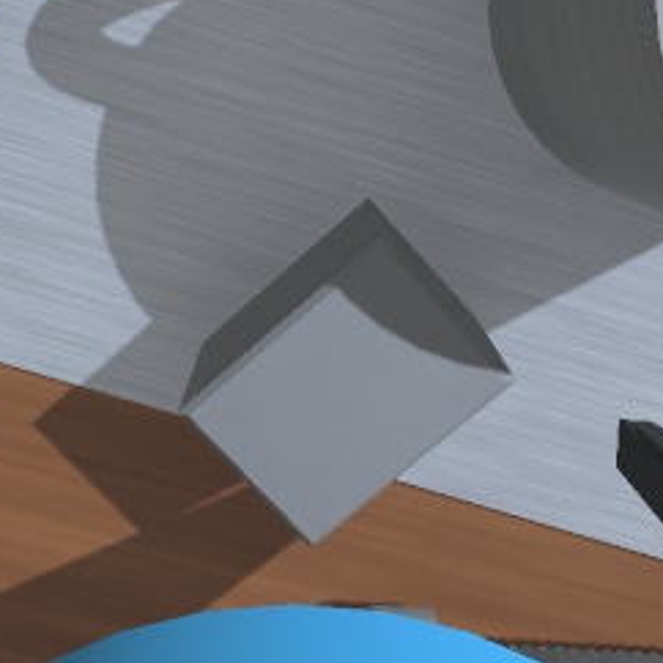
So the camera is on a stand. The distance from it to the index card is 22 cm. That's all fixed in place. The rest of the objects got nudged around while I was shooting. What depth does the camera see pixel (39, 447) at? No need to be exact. 19 cm
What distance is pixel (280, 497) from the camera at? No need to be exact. 15 cm
